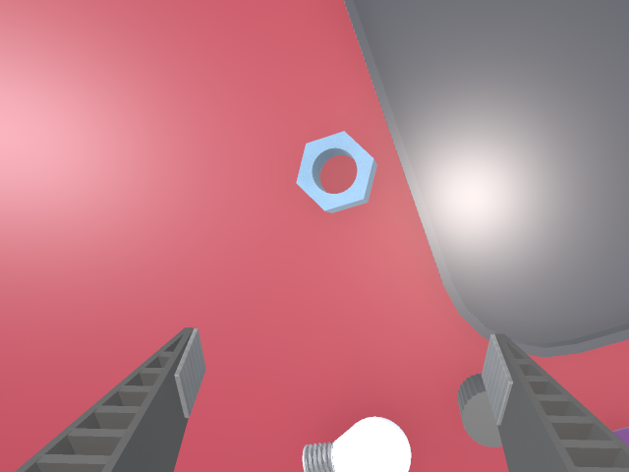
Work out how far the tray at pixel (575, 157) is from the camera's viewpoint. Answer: Approximately 241 mm.
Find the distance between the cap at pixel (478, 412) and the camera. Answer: I'd estimate 223 mm.
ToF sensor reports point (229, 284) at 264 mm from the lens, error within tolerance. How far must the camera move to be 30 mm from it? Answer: That would be 234 mm.
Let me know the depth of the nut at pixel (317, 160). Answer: 240 mm from the camera.
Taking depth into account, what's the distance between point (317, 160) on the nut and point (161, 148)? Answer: Straight line: 97 mm.
